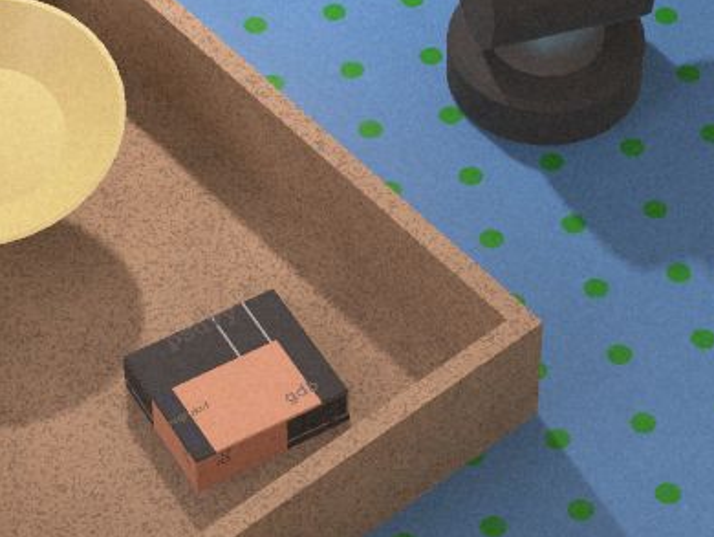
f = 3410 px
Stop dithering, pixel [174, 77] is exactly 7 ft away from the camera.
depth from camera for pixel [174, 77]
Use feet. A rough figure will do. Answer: 7 ft
